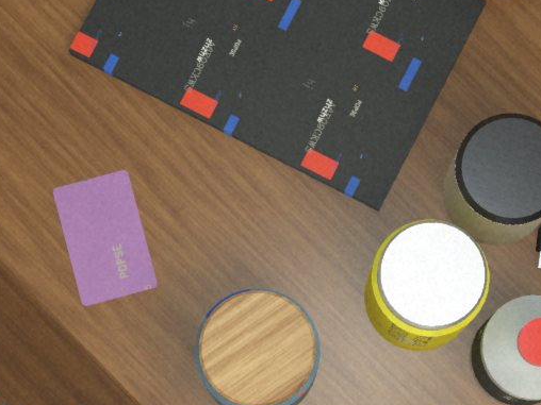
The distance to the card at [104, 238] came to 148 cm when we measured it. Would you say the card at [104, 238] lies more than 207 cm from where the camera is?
No.
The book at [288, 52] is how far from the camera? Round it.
149 cm.
